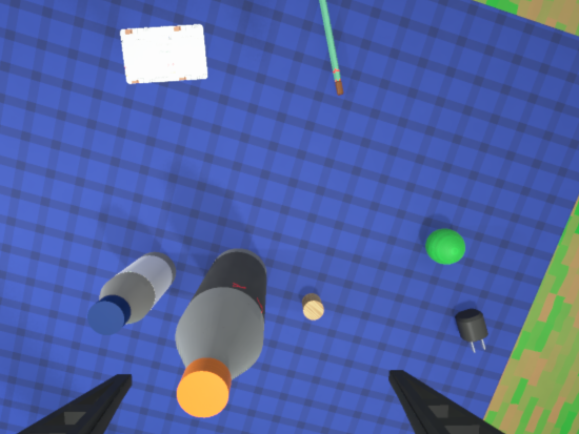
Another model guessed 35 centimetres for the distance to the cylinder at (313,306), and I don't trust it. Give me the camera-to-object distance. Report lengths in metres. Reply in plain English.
The depth is 0.372m.
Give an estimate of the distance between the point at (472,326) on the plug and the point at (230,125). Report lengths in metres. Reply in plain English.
I get 0.359m.
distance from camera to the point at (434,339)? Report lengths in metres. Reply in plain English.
About 0.41m from the camera.
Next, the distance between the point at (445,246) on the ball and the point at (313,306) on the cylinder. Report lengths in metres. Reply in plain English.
0.157m
